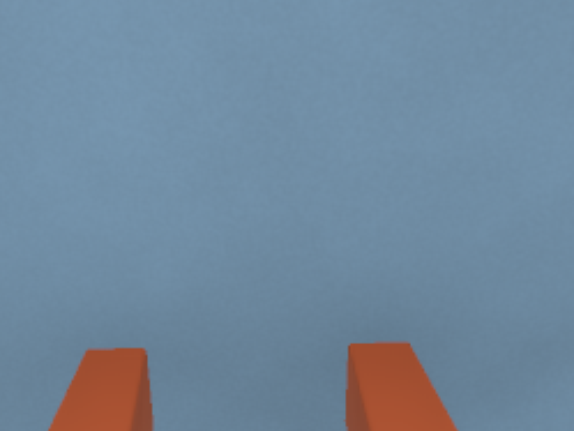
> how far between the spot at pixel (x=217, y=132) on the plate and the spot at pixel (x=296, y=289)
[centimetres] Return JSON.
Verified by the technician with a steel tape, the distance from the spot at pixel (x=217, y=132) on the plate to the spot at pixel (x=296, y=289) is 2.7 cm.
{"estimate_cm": 2.7}
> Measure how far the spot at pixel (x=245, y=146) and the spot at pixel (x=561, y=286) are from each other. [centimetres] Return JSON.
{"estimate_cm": 5.1}
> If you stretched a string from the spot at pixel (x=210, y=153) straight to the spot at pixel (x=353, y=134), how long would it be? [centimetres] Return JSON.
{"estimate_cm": 2}
